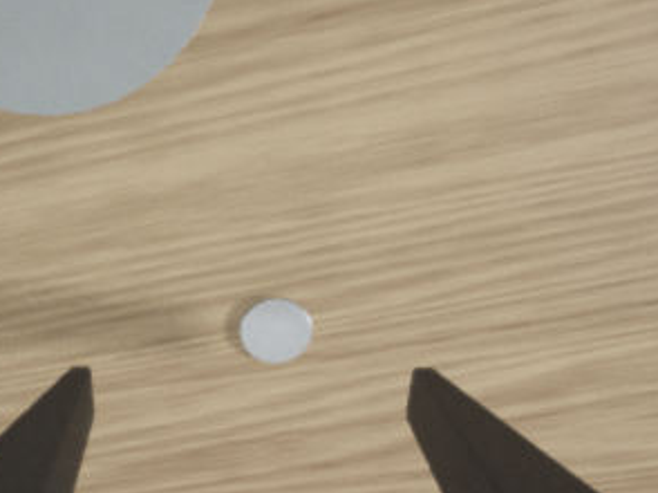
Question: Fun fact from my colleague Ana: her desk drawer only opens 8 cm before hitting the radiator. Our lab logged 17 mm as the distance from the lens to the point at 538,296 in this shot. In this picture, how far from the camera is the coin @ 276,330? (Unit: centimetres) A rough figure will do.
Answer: Maybe 16 cm.

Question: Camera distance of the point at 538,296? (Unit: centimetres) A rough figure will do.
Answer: 17 mm can't be right. It looks like about 17 cm.

